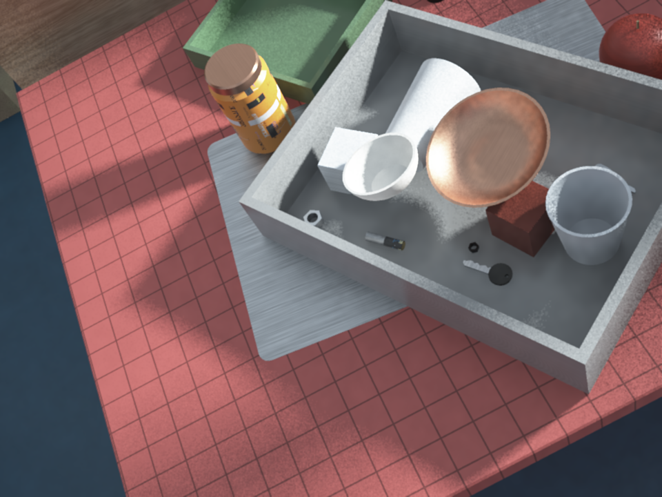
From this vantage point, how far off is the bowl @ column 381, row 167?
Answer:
Looks like 94.3 centimetres.
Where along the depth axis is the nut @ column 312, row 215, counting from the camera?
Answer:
The depth is 99.4 centimetres.
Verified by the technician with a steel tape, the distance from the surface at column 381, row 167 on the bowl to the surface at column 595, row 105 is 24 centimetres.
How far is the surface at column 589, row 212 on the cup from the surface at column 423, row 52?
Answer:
Straight line: 30.1 centimetres.
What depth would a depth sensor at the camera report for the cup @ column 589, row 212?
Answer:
That's 89.1 centimetres.
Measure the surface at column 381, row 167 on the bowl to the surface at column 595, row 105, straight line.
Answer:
24 centimetres
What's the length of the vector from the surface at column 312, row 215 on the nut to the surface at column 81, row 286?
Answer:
Straight line: 29.5 centimetres.
